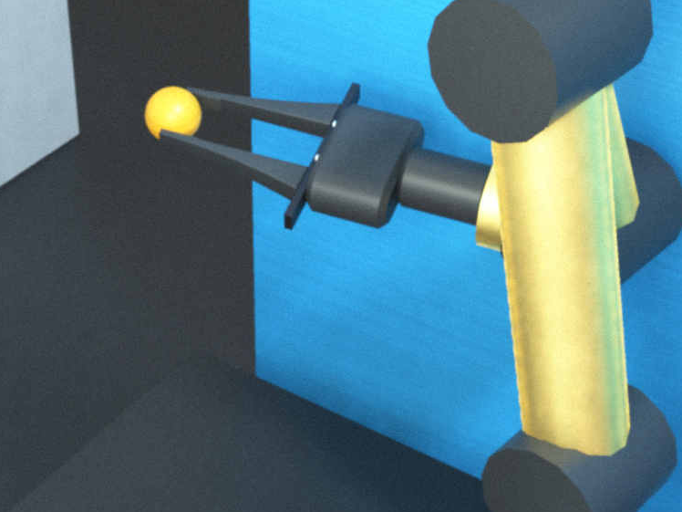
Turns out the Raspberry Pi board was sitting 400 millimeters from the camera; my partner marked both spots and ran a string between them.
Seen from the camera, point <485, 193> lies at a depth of 1082 millimeters.
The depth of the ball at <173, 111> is 1147 millimeters.
